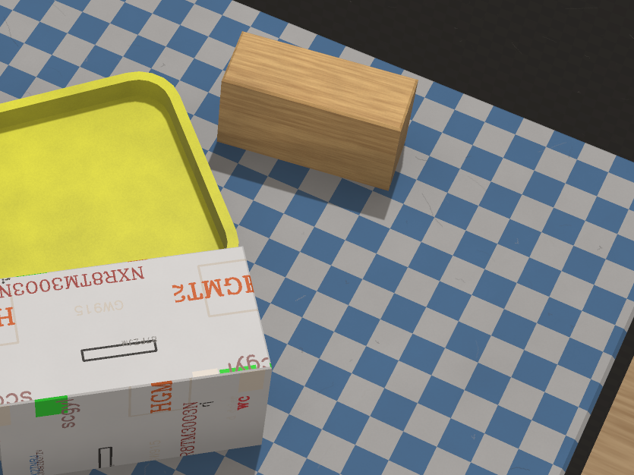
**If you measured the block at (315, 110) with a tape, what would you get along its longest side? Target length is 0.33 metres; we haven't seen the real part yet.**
0.097 metres

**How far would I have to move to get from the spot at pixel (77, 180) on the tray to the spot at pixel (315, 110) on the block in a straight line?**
0.131 metres

